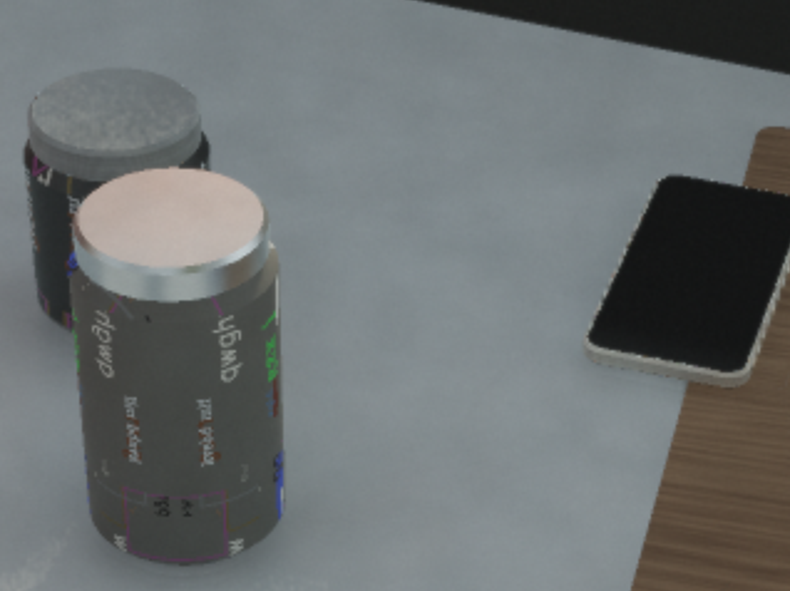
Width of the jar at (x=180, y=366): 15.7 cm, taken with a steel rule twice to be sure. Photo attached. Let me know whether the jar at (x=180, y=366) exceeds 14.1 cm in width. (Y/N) Y
